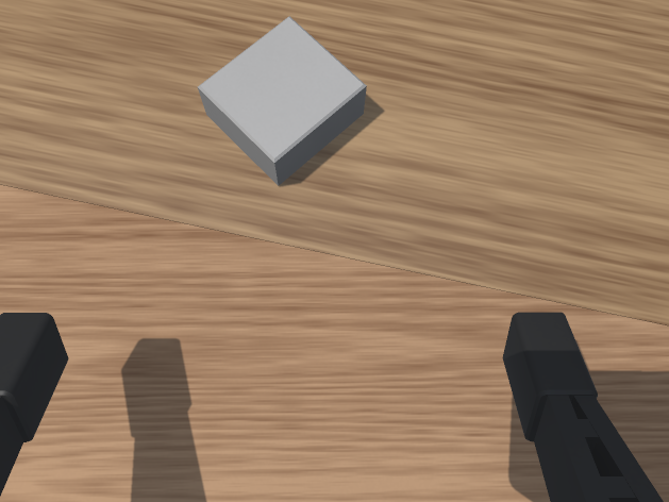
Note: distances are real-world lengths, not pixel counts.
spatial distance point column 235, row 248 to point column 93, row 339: 4.1 cm
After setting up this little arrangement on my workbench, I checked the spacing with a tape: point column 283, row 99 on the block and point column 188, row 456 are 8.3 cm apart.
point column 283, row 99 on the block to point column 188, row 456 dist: 8.3 cm
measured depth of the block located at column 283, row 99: 14.9 cm
